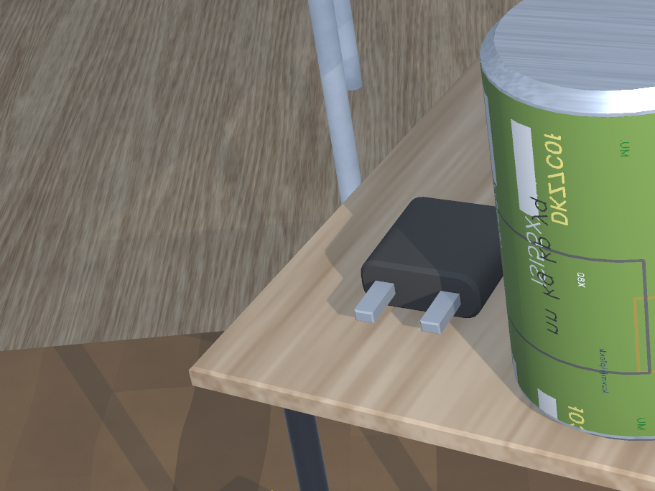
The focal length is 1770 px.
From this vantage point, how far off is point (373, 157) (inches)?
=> approx. 90.7 inches
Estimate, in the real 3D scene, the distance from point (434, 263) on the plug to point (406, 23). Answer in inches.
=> approx. 82.7 inches
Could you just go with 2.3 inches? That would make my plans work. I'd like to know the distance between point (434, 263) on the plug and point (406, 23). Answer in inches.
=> approx. 82.7 inches
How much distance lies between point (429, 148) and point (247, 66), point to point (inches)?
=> approx. 77.1 inches
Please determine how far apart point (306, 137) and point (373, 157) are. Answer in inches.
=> approx. 4.6 inches
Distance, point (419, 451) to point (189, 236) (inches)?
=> approx. 53.9 inches
